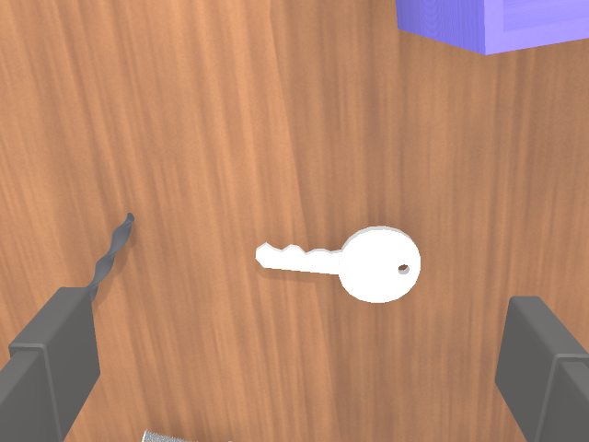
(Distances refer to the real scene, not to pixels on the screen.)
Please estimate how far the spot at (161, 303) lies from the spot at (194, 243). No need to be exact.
0.03 meters
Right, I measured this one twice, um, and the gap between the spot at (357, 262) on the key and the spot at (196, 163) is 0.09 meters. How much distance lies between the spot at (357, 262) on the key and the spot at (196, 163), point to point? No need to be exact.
0.09 meters
